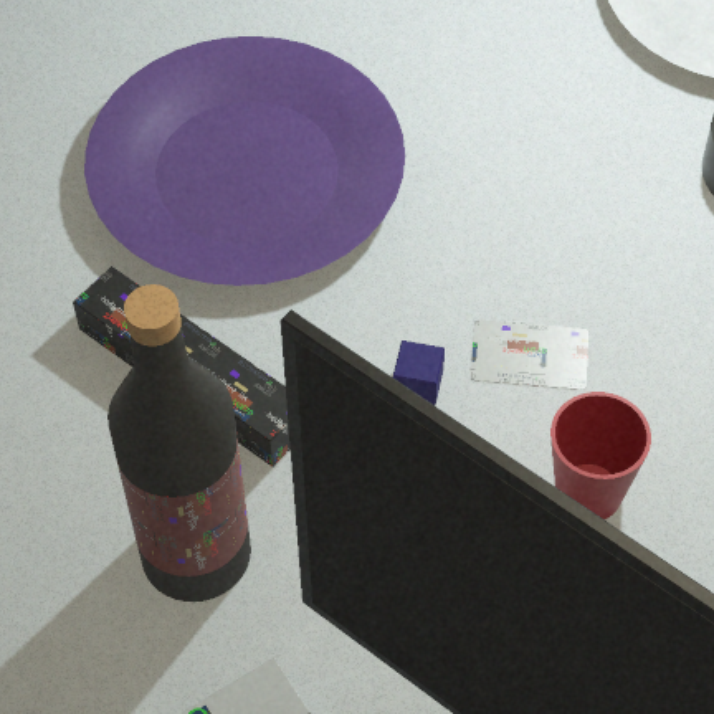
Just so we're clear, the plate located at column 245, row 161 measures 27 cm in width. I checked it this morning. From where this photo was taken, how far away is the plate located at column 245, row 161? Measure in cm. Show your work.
Real size ≈ 27.0 cm (from the question)
Edge pixels: (85, 161), (404, 161)
Size in the image = 404 − 85 = 319 px
Focal length ≈ 1790 px
Depth = focal length × real size / size in the image = 1790 × 27.0 / 319 = 151.5 cm
